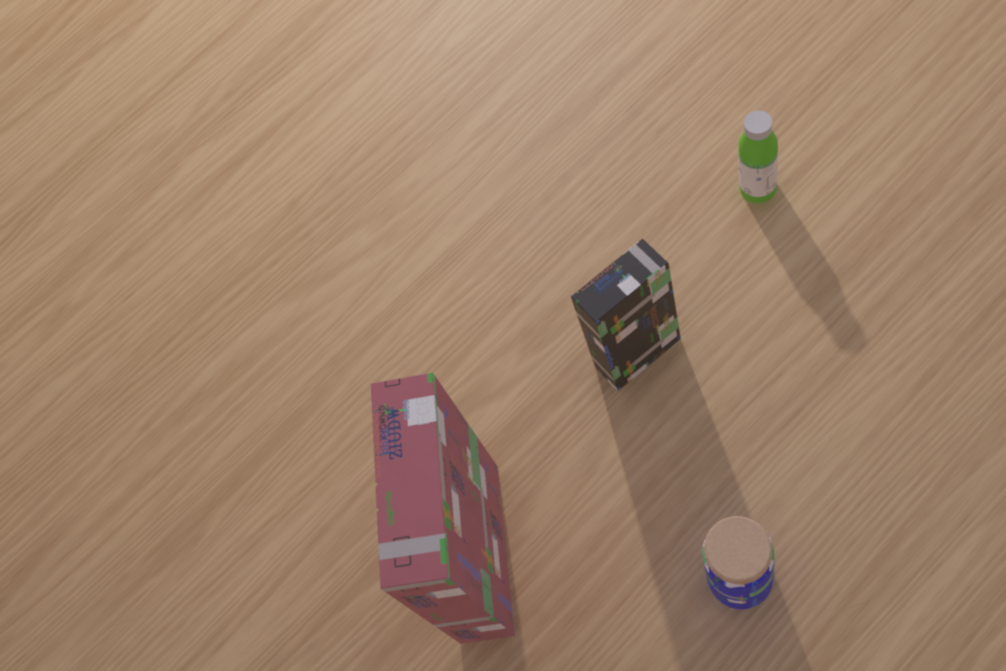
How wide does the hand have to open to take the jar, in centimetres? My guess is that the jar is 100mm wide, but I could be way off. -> About 6.3 cm across.
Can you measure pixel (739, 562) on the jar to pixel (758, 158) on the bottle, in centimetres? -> It comes to 46.3 cm.
